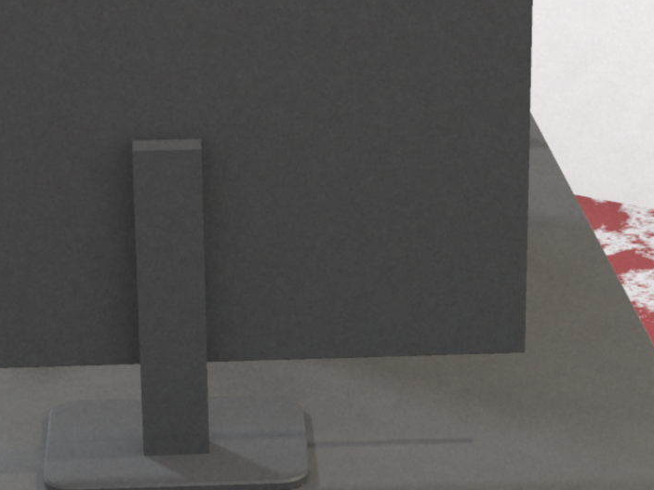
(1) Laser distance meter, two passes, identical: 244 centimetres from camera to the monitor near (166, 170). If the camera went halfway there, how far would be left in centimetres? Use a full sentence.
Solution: It works out to 122 centimetres.
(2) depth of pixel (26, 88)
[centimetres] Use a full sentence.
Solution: Pixel (26, 88) sits 244 centimetres from the camera.
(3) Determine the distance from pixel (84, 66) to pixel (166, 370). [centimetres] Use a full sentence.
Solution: The vector from pixel (84, 66) to pixel (166, 370) has a length of 31 centimetres.
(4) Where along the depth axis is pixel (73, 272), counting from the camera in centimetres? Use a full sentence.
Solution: Pixel (73, 272) sits 251 centimetres from the camera.
